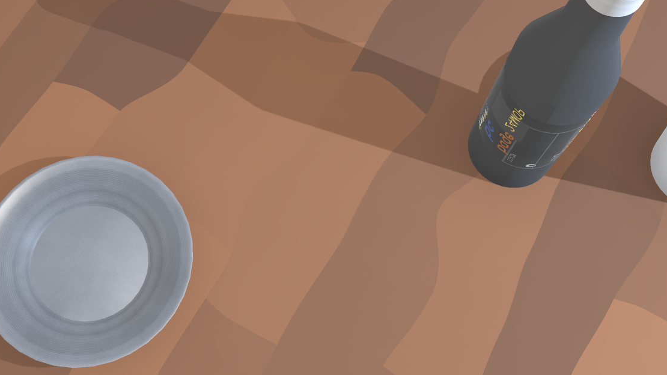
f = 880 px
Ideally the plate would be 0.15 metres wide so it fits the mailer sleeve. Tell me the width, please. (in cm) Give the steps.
Depth ≈ 57.7 cm
Endpoints: (5, 340), (163, 183)
Apparent size = √((163 - 5)² + (340 - 183)²) = 223 px
Real size = depth × apparent size / focal length = 57.7 × 223 / 880 = 14.6 cm
